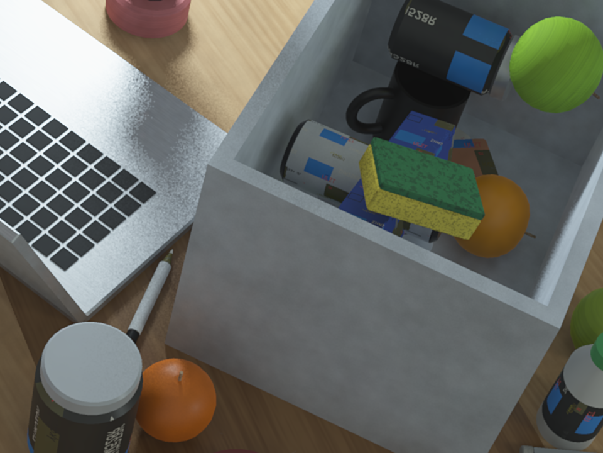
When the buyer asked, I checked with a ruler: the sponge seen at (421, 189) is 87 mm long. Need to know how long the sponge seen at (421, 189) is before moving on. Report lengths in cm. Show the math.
Physical size ≈ 8.7 cm (your figure)
So the length is 8.7 cm.
